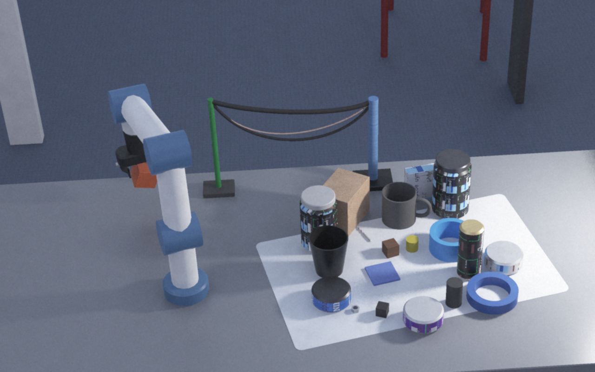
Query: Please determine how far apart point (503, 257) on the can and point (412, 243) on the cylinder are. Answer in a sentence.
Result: Measured point to point, point (503, 257) on the can and point (412, 243) on the cylinder are 0.21 m apart.
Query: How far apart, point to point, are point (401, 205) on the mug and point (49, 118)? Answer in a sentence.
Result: A straight line from point (401, 205) on the mug to point (49, 118) would be 1.97 m long.
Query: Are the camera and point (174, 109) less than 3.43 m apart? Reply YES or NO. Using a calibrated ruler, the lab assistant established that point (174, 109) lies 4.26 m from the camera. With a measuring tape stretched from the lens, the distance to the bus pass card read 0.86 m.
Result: NO
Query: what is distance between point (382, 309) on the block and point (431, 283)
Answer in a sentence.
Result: The direct distance between point (382, 309) on the block and point (431, 283) works out to 0.16 m.
